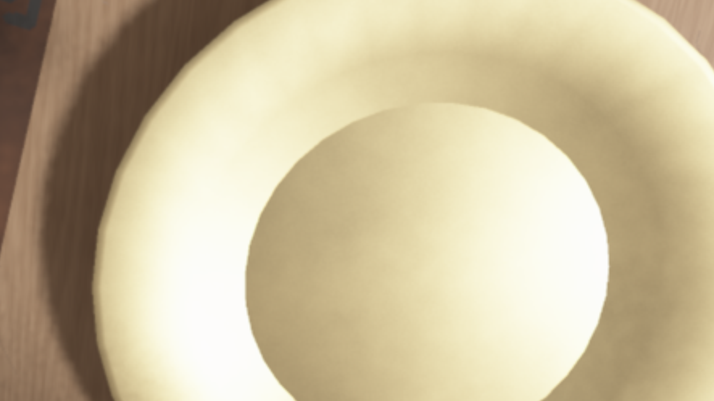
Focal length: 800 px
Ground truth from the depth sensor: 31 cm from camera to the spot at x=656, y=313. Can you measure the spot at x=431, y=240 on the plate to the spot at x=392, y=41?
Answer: Between the spot at x=431, y=240 on the plate and the spot at x=392, y=41, the distance is 7.6 cm.
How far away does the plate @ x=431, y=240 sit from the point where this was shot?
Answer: The camera is separated from the plate @ x=431, y=240 by 29.9 cm.
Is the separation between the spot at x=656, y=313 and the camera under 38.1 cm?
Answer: yes
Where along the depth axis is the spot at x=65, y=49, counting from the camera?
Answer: The distance between the lens and the spot at x=65, y=49 is 26.9 cm.
